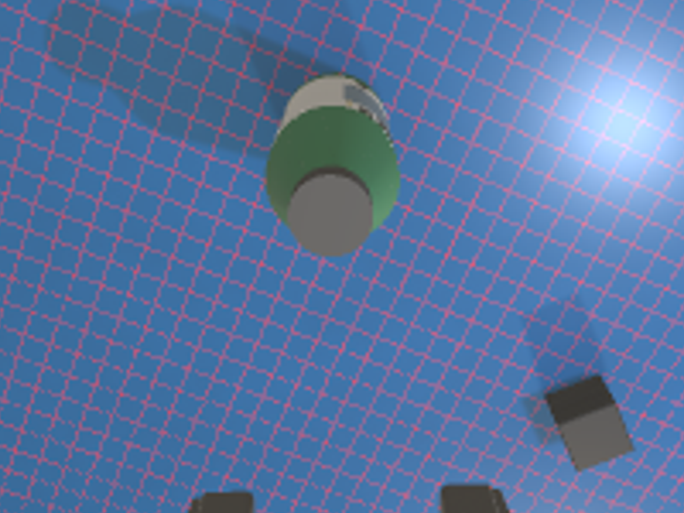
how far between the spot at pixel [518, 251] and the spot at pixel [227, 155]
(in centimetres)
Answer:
16.8 cm
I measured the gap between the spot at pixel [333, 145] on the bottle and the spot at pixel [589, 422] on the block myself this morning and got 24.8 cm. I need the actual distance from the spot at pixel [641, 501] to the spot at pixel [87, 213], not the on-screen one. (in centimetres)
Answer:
38.1 cm
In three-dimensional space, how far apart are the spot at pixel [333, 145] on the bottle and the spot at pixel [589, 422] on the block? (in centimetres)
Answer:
24.8 cm
